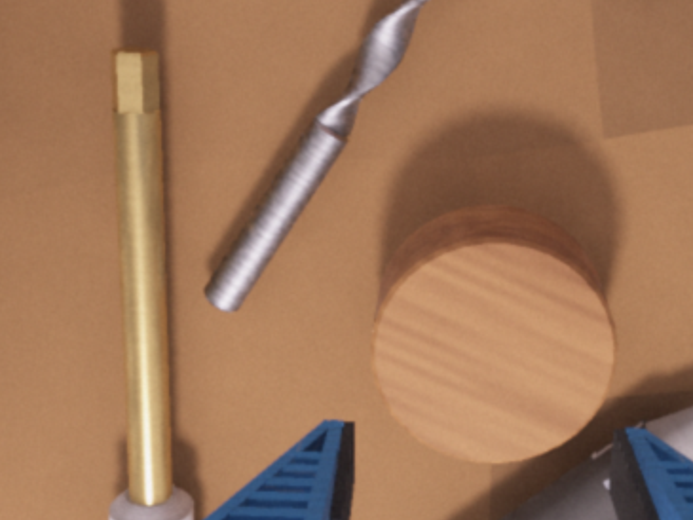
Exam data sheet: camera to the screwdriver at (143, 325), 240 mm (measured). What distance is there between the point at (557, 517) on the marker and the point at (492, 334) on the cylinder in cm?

5.2

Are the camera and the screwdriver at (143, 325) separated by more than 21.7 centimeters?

yes

